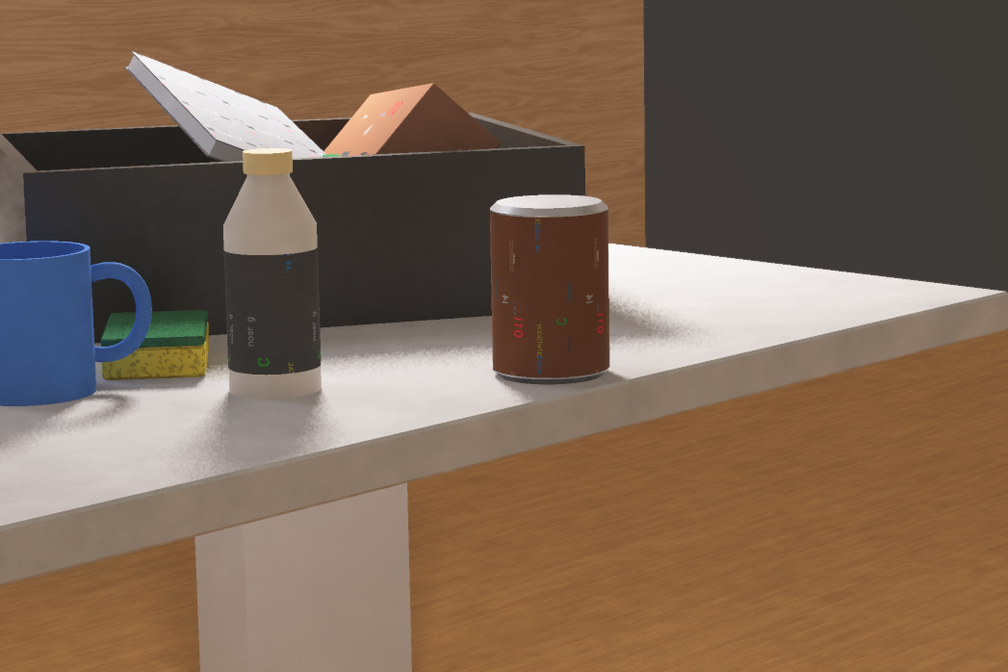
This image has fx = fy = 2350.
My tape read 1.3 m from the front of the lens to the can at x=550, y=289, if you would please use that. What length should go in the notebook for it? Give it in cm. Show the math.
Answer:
Distance from the camera = 130.0 cm (from the question)
Edges: (548, 194), (551, 383)
Size in the image = sqrt((551 - 548)^2 + (383 - 194)^2) = 189 px
True size = distance from the camera * size in the image / focal length = 130.0 * 189 / 2350 = 10.5 cm
